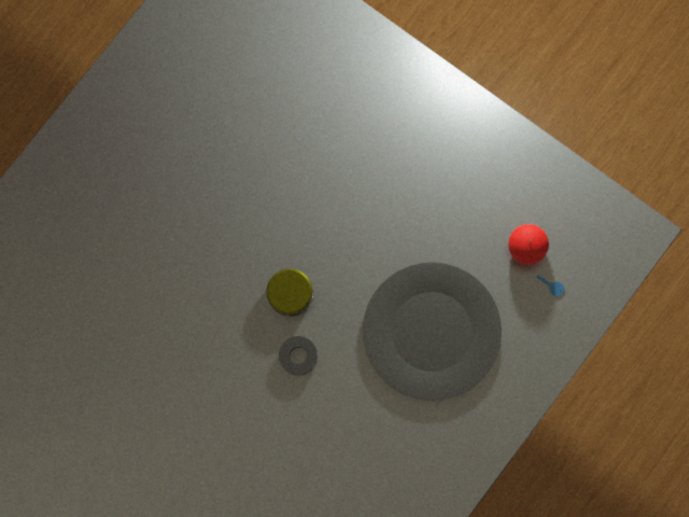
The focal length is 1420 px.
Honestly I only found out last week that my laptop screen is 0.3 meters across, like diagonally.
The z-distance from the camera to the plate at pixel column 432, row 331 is 2.6 meters.
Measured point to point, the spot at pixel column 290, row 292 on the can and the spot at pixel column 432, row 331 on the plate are 0.27 meters apart.
